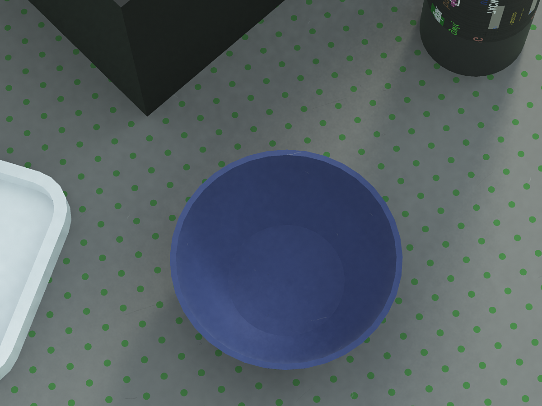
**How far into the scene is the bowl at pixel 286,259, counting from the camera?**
68.7 centimetres

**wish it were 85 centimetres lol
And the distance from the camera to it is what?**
68.7 centimetres

